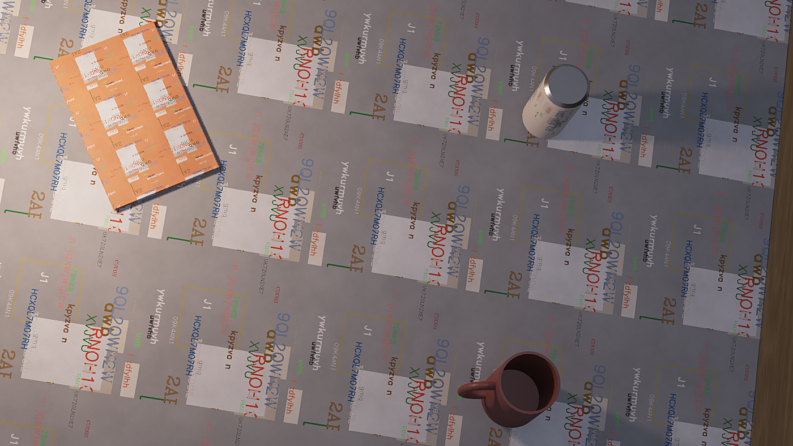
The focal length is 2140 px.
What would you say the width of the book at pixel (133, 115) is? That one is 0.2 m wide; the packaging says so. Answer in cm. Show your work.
Real size: about 20.0 cm (from the question)
No estimate is needed, so the answer is 20.0 cm.
